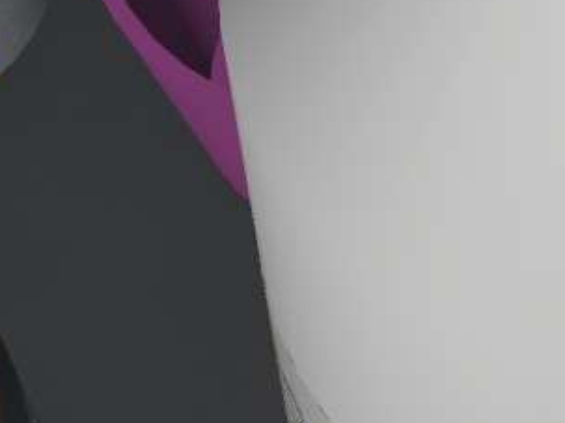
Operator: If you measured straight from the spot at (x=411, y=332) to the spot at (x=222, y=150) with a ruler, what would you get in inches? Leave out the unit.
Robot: 7.9
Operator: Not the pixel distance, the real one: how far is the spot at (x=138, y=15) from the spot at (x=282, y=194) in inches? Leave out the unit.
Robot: 7.2
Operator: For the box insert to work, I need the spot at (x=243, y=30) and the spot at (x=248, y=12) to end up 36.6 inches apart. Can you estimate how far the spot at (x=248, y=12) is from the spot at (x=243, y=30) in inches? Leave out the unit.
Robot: 0.1
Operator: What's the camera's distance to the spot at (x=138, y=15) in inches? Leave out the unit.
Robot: 19.7
